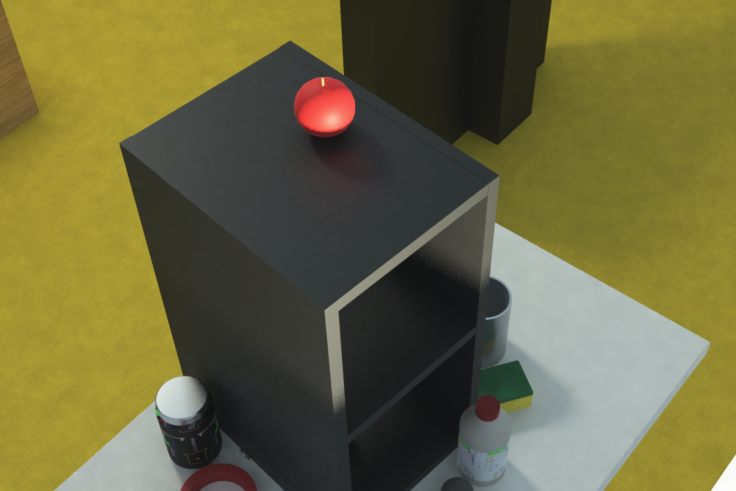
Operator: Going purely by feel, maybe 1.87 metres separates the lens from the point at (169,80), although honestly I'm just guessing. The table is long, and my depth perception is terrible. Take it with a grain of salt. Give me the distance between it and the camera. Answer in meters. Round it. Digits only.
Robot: 2.98
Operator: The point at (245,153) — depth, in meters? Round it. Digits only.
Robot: 1.08
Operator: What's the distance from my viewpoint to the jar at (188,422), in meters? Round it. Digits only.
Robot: 1.3
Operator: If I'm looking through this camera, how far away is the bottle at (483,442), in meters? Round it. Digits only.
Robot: 1.28
